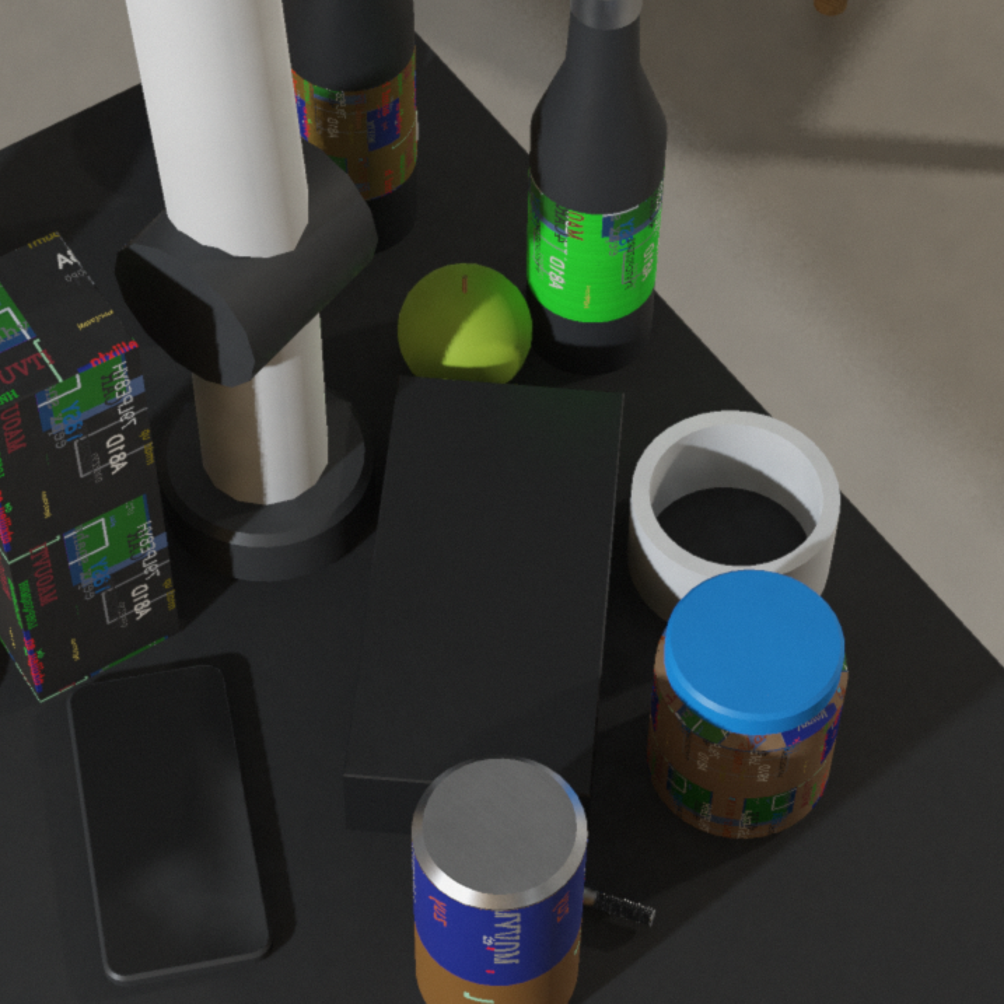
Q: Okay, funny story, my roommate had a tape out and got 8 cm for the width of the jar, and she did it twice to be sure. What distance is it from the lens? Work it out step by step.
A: True span ≈ 8.0 cm (as stated)
Opposite edges: (653, 685), (838, 722)
Span in pixels = √((838 - 653)² + (722 - 685)²) = 189 px
Focal length ≈ 2960 px
Distance = focal length · true span / span in pixels = 2960 · 8.0 / 189 = 125.3 cm
